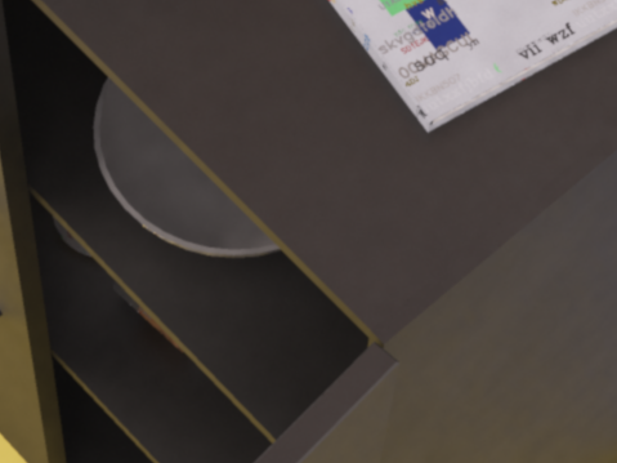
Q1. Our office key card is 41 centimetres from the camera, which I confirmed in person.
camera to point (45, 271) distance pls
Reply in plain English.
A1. About 143.9 centimetres from the camera.

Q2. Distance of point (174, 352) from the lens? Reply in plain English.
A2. I'd estimate 141.8 centimetres.

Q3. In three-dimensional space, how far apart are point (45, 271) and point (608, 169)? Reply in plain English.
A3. roughly 51.8 centimetres

